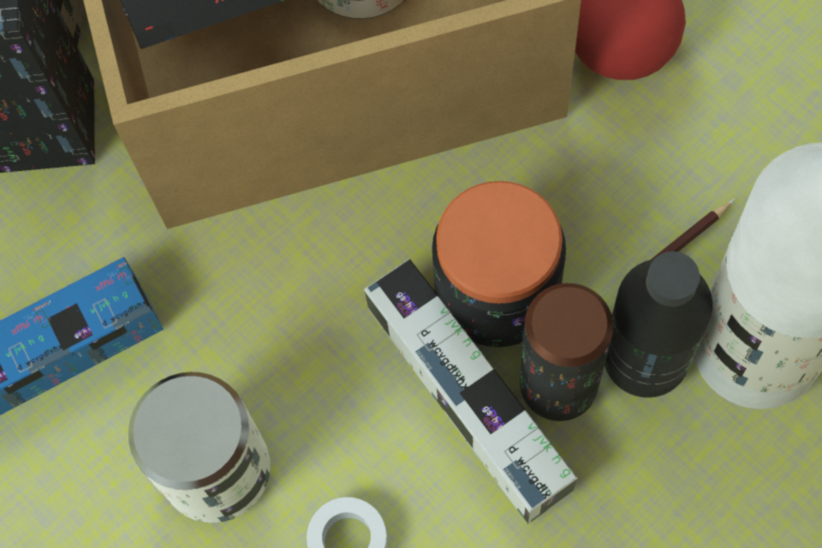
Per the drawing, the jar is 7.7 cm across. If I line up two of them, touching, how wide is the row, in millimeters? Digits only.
154
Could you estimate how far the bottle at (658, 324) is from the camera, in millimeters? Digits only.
896
